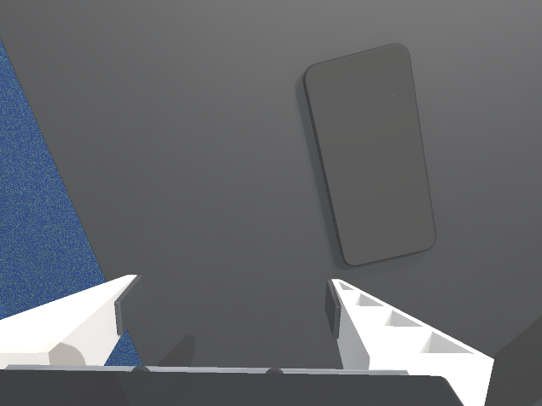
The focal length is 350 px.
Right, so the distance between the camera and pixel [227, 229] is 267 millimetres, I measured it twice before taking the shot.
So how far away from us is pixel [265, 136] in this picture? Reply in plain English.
Measured from the camera, pixel [265, 136] is 250 millimetres away.
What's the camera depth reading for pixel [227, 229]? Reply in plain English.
The distance from the camera to pixel [227, 229] is 267 millimetres.
